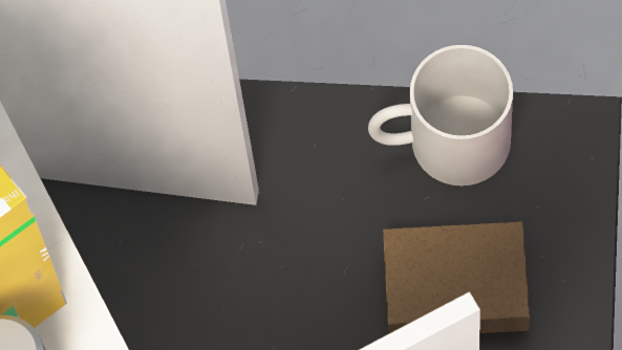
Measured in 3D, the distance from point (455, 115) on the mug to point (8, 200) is 0.8 metres.
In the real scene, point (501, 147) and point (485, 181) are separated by 0.05 metres, point to point.
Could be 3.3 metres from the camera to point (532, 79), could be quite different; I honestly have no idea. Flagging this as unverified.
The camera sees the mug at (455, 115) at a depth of 2.47 metres.
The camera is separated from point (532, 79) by 3.4 metres.
